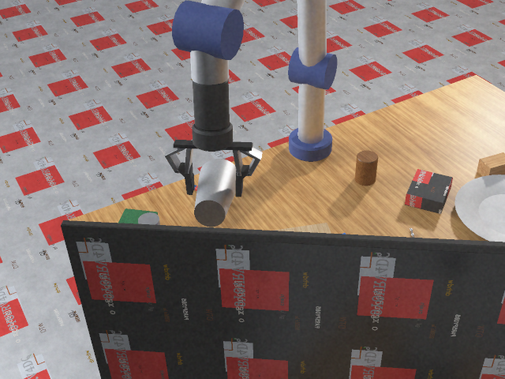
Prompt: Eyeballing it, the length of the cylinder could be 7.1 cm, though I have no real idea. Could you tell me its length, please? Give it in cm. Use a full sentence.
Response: The span of the cylinder along its longest direction is 6.7 cm.

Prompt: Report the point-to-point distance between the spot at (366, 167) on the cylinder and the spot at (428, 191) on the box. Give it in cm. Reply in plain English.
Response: Straight-line distance, the spot at (366, 167) on the cylinder to the spot at (428, 191) on the box: 12.6 cm.

